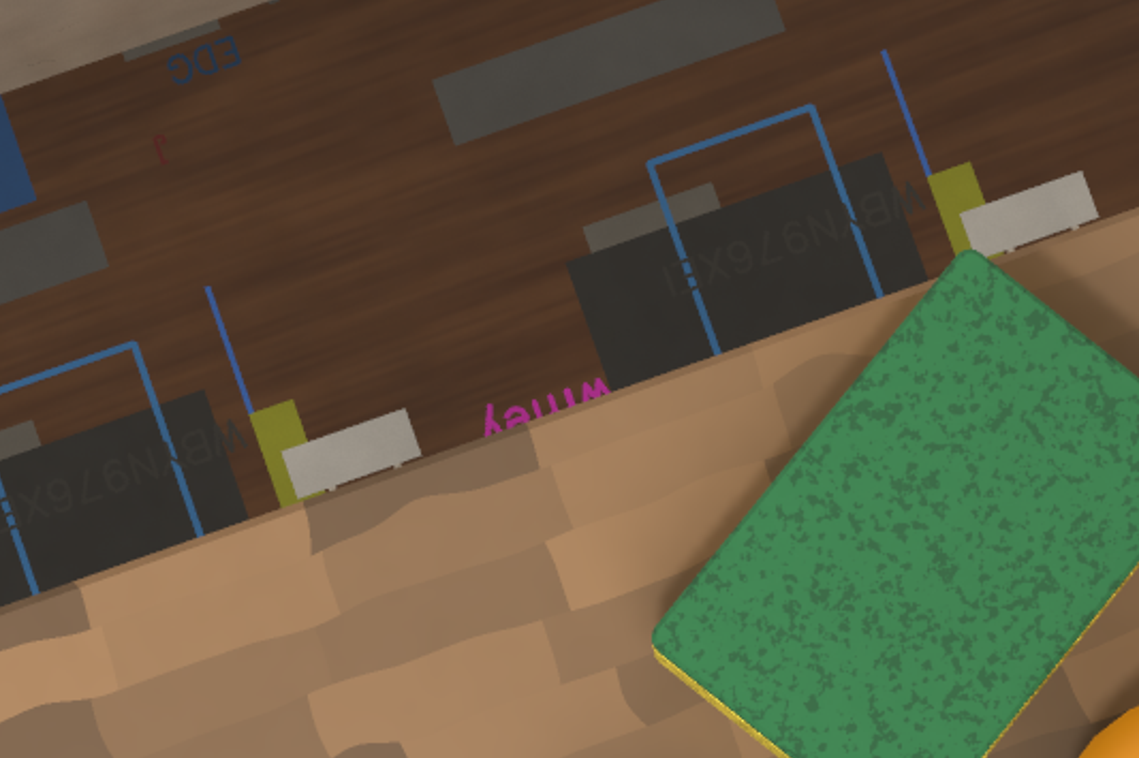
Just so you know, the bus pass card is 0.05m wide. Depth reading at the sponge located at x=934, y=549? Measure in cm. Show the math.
Actual span ≈ 6.9 cm
Opposite edges: (804, 444), (1068, 655)
Span in the image = √((1068 − 804)² + (655 − 444)²) = 338 px
Focal length ≈ 6220 px
Depth = focal length × actual span ÷ span in the image = 6220 × 6.9 ÷ 338 = 127.0 cm
